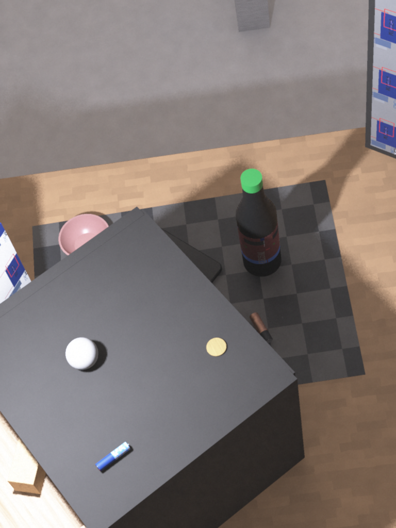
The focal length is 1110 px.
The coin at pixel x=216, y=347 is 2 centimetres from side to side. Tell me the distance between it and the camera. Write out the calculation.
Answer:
Physical size = 2.0 cm, as given
Edge pixels: (206, 347), (226, 347)
Size in pixels = 226 - 206 = 20 px
Depth = focal length · physical size / size in pixels = 1110 · 2.0 / 20 = 111.0 cm
